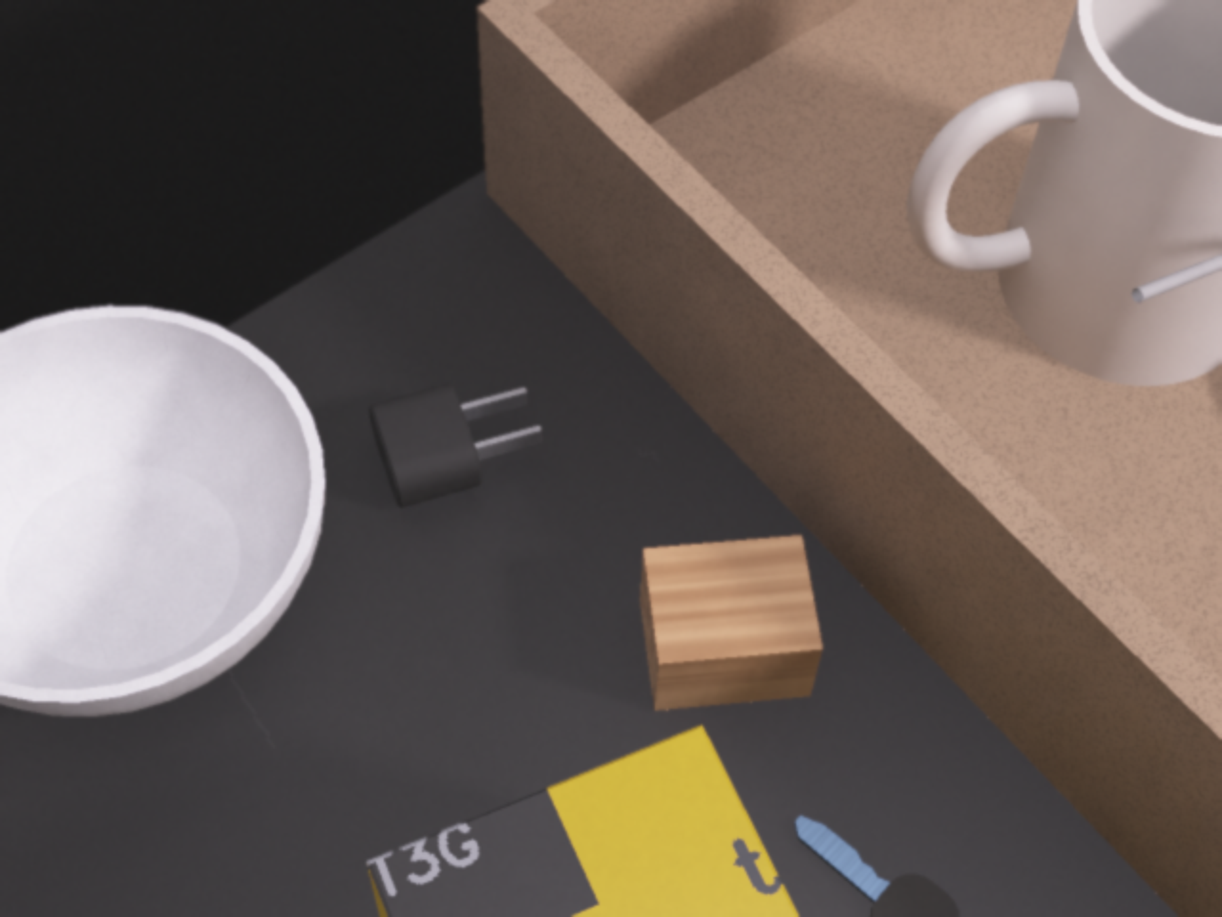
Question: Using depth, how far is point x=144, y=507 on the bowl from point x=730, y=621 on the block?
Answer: 6.2 inches

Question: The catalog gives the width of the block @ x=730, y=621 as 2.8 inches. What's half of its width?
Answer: 1.4 inches

